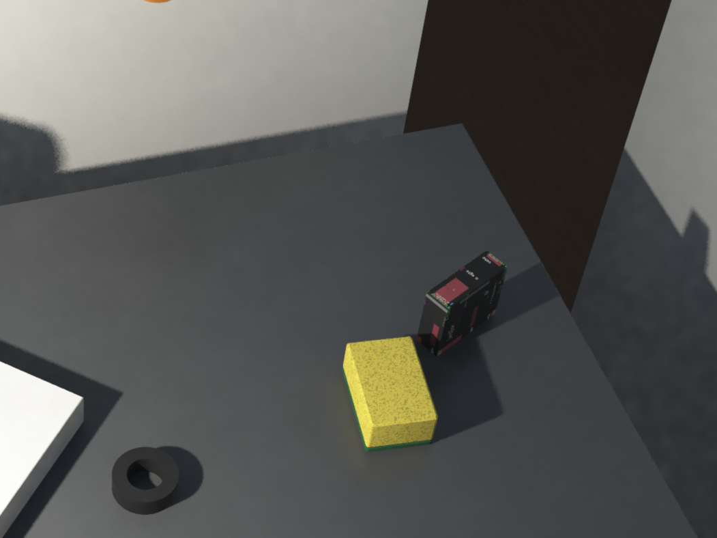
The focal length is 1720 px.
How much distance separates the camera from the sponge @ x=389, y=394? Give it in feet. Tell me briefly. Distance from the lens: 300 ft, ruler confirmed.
About 5 ft, going by the photo. Is 300 ft a typo?
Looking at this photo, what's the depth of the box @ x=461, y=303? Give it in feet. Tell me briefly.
Roughly 5.2 ft.
